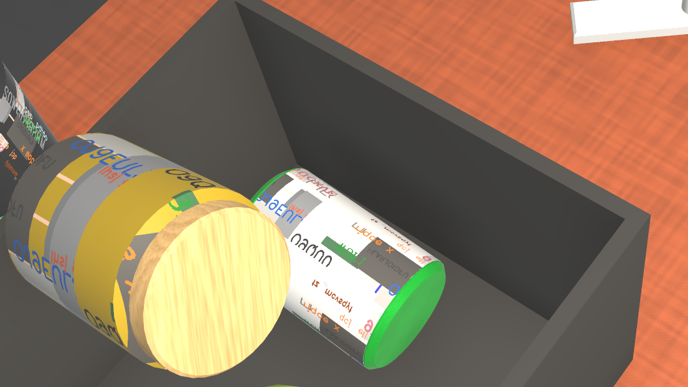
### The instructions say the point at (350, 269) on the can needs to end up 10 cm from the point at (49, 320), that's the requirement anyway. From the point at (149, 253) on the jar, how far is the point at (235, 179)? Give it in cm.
The 3D distance between the point at (149, 253) on the jar and the point at (235, 179) comes to 22.6cm.

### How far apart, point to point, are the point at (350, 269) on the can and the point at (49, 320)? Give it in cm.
The point at (350, 269) on the can and the point at (49, 320) are 16.8cm apart.

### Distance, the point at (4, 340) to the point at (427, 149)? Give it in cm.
The distance from the point at (4, 340) to the point at (427, 149) is 24.5cm.

